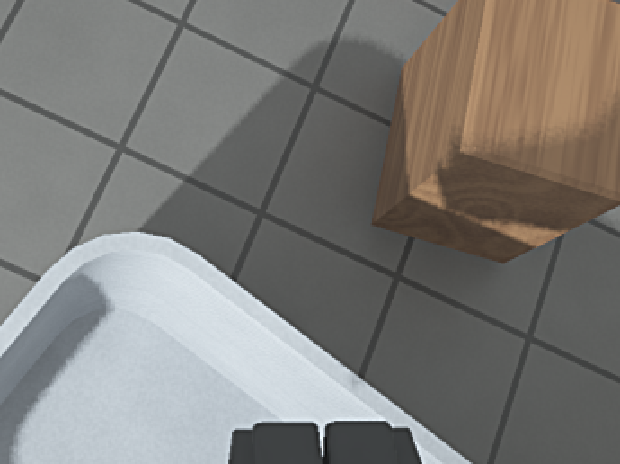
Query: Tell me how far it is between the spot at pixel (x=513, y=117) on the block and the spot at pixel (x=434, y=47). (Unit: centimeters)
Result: That's roughly 4.1 centimetres.
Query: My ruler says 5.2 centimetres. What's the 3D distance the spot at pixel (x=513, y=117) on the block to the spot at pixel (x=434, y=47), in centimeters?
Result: 5.2 centimetres, going by the figure you gave.
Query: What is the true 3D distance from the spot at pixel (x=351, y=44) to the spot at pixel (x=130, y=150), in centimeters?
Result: Straight line: 8.2 centimetres.
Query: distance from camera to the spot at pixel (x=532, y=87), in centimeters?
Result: The camera is 23.7 centimetres from the spot at pixel (x=532, y=87).
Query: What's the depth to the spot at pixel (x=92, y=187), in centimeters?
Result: That's 26.8 centimetres.
